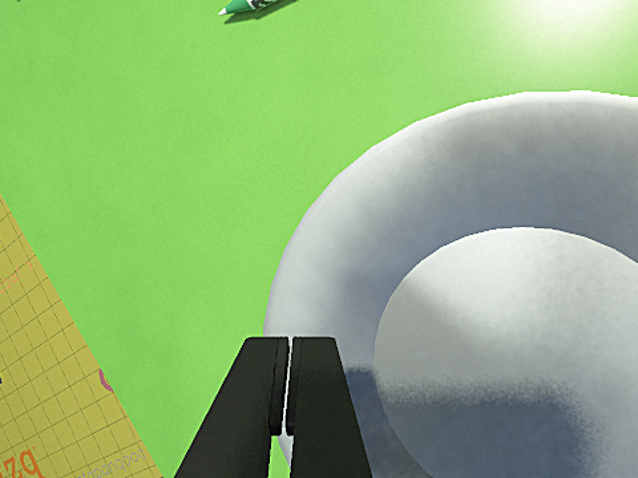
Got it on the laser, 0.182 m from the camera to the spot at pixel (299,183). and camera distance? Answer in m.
0.182 m.
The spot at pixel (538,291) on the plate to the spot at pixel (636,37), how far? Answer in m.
0.081 m.
